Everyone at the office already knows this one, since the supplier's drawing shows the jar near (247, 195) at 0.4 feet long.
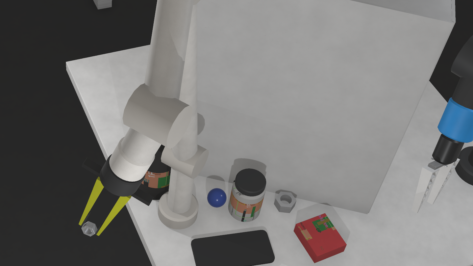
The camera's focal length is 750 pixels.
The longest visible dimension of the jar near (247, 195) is 0.4 feet.
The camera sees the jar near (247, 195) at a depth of 5.1 feet.
